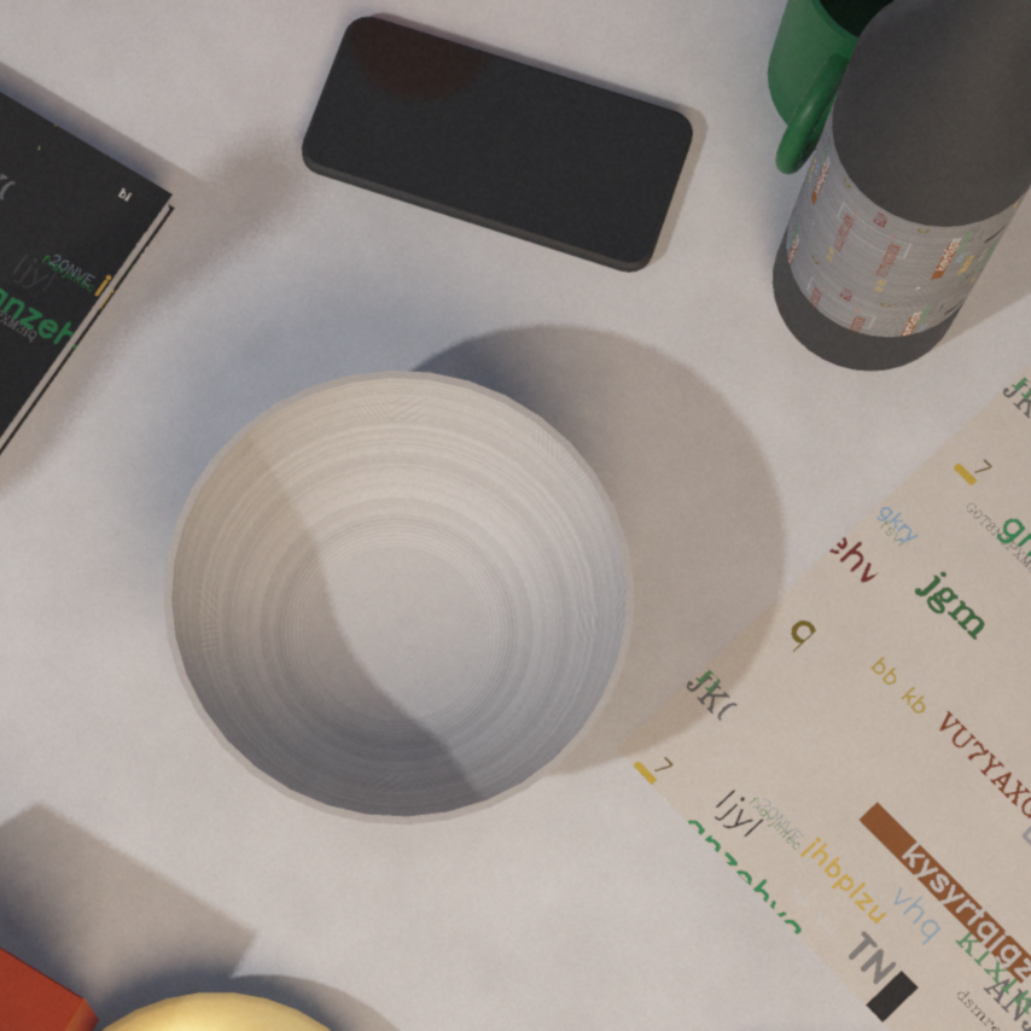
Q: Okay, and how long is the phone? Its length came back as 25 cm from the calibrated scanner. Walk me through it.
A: Physical size ≈ 25.0 cm (given)
So the length is 25.0 cm.
